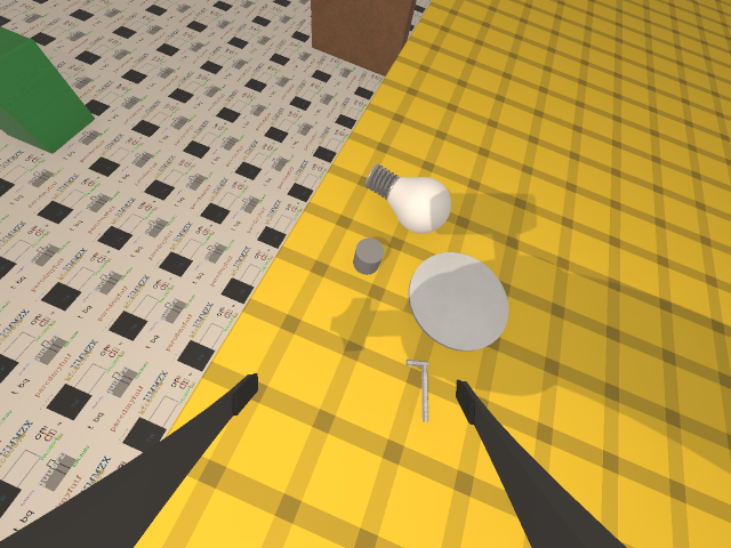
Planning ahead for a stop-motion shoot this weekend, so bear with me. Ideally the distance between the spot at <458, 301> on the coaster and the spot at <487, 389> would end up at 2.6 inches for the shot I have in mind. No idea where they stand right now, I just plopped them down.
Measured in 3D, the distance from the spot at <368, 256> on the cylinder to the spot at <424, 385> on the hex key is 4.5 inches.
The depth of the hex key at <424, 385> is 9.4 inches.
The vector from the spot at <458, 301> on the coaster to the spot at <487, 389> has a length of 3 inches.
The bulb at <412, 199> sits 10.2 inches from the camera.
